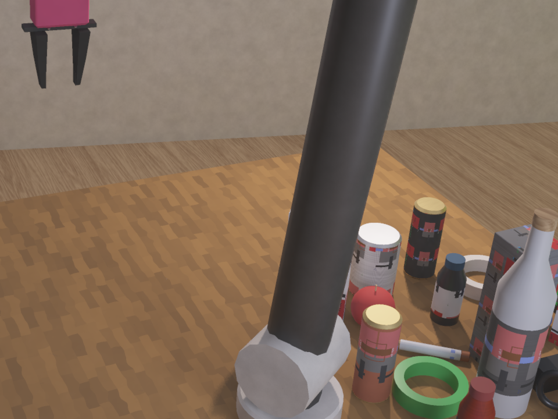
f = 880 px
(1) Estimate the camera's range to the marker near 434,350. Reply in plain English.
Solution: It's roughly 1.3 m from the lens.
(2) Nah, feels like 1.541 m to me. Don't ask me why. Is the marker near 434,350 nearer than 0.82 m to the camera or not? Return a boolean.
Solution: false
